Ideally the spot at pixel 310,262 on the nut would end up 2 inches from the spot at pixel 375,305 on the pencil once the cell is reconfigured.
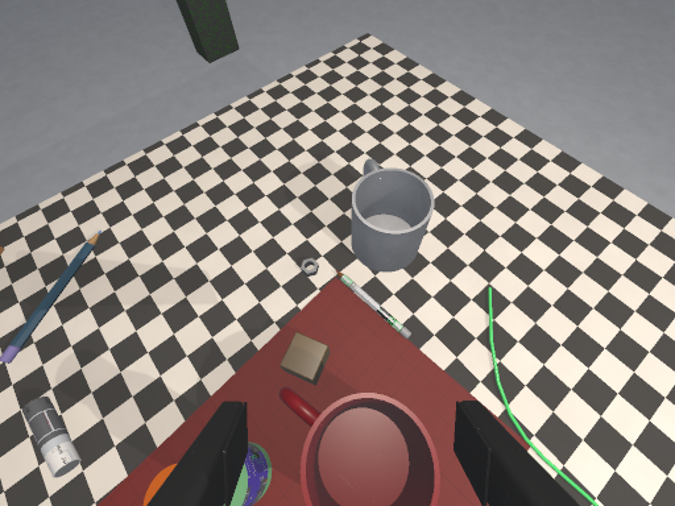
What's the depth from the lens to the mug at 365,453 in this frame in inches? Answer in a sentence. The mug at 365,453 sits about 10 inches away.
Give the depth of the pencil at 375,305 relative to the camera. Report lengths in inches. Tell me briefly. 13 inches.
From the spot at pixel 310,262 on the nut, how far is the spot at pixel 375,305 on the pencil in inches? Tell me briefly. Around 3 inches, point to point.
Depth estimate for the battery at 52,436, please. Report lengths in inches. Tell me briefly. Approximately 10 inches.
